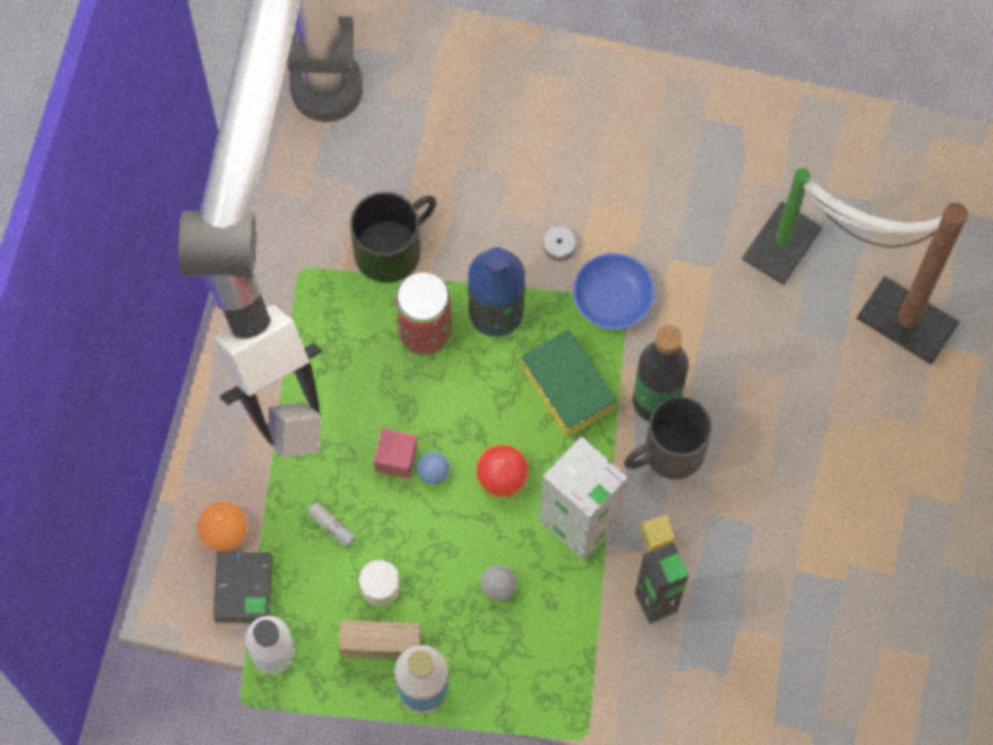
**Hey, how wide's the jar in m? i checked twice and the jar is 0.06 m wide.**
0.06

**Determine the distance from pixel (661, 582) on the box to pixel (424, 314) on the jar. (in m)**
0.41

